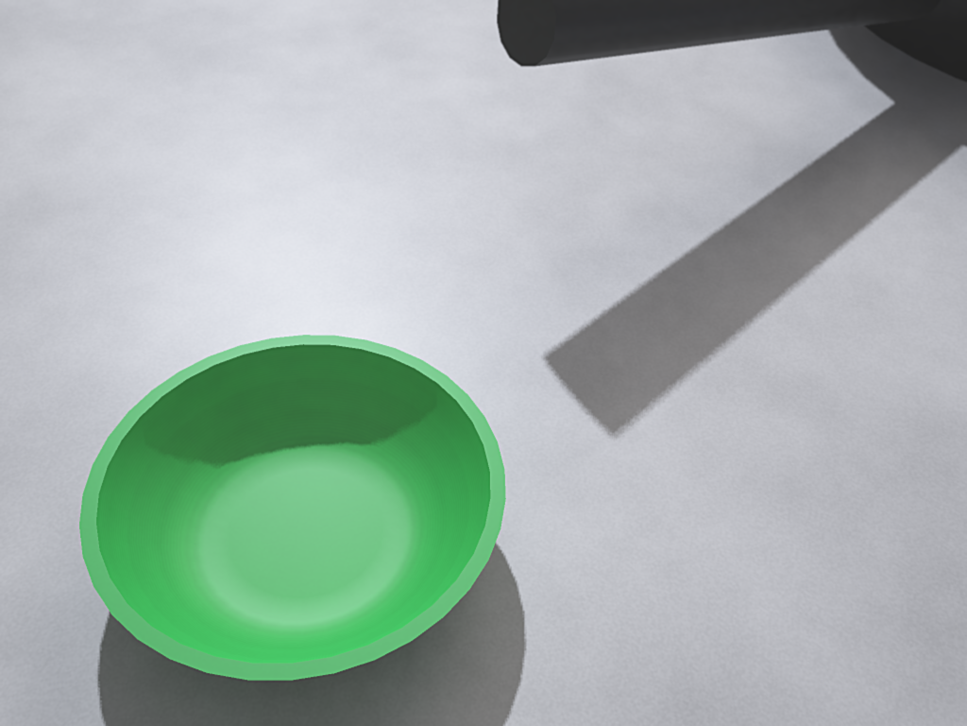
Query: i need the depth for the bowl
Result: around 20 cm
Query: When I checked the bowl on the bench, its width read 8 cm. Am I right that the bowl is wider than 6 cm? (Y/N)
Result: Y
